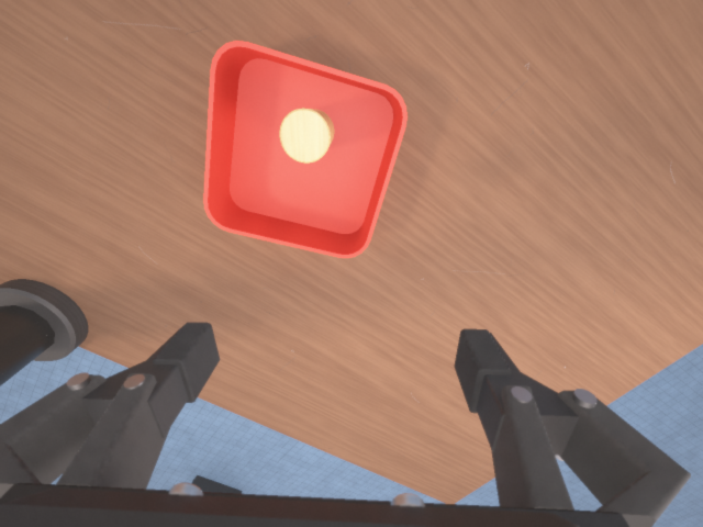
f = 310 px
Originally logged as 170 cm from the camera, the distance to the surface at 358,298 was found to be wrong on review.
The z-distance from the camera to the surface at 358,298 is 31 cm.
